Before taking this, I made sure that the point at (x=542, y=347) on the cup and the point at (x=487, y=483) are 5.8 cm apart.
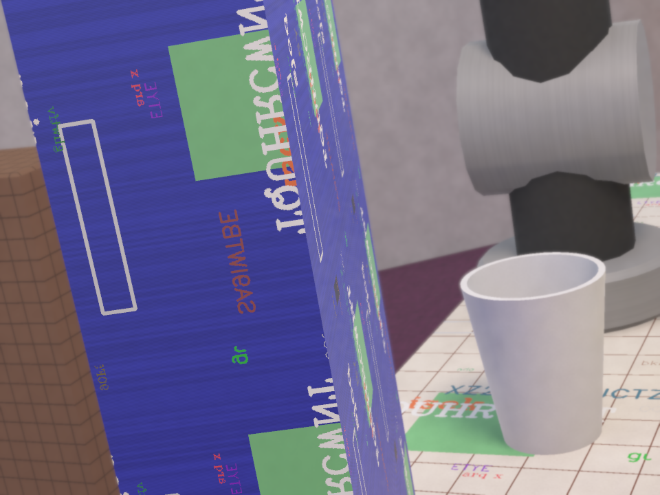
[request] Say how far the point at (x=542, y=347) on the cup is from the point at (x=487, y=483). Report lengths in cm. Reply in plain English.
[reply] The point at (x=542, y=347) on the cup and the point at (x=487, y=483) are 5.8 cm apart.
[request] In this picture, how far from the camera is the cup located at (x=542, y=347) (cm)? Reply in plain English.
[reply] The camera sees the cup located at (x=542, y=347) at a depth of 45.7 cm.
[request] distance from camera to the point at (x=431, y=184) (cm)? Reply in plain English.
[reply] The depth at the point at (x=431, y=184) is 286.8 cm.
